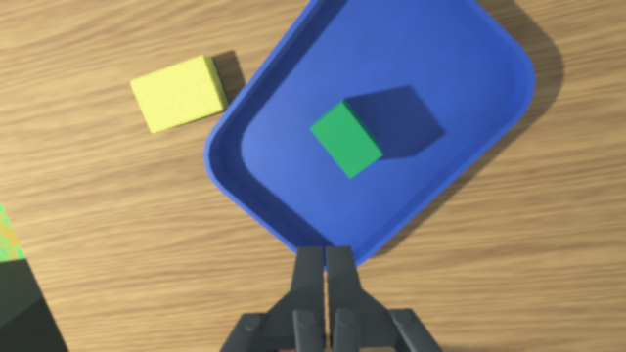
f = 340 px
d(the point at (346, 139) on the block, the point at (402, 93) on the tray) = 3.6 inches
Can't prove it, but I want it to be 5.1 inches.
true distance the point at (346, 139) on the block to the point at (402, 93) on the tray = 3.6 inches
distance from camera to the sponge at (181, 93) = 14.2 inches
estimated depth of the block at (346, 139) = 12.5 inches
